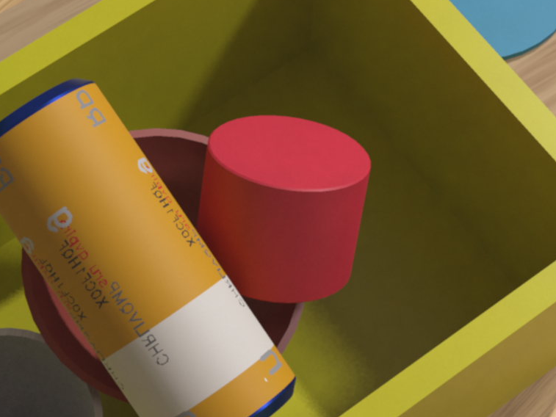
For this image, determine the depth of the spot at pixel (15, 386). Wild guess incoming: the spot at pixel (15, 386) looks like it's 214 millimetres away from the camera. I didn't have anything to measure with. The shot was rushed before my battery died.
Approximately 624 millimetres

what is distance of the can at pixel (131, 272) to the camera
Approximately 517 millimetres

